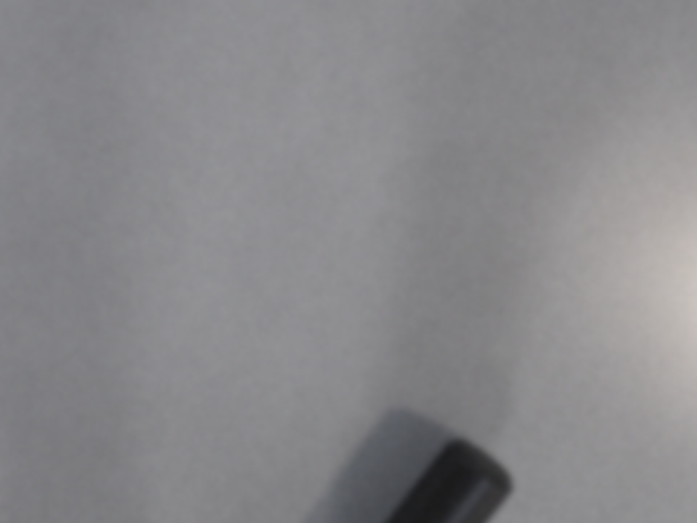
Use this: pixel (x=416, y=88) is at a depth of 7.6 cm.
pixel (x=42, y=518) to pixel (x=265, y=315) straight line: 1.9 cm.
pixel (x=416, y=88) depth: 7.6 cm.
